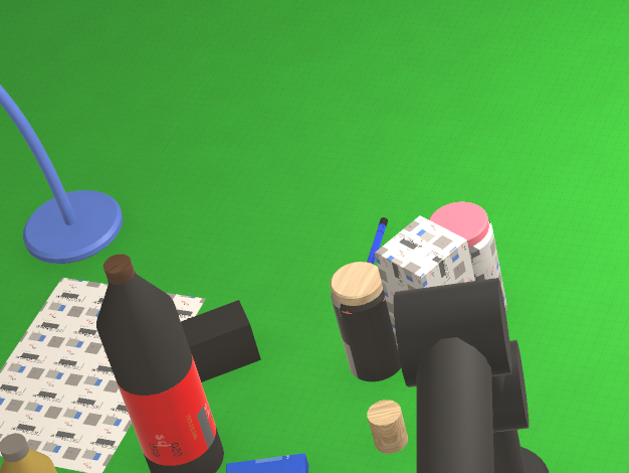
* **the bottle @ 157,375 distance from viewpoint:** 219 cm
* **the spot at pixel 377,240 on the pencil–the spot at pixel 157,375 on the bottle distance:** 46 cm
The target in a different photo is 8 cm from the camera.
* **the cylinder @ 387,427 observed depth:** 225 cm
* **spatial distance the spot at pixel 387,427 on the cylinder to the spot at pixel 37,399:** 47 cm
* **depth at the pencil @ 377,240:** 254 cm
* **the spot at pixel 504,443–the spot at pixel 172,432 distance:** 39 cm
